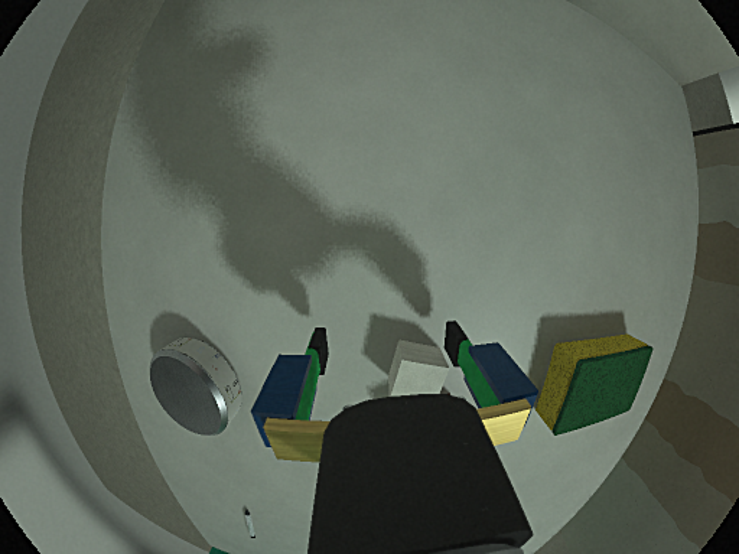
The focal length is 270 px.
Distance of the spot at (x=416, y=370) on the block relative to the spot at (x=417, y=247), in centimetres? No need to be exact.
8
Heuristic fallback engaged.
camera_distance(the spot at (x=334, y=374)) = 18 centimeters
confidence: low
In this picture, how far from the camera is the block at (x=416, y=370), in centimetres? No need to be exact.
15
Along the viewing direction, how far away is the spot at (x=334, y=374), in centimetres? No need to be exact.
19
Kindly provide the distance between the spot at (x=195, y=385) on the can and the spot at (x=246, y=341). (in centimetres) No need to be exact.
6
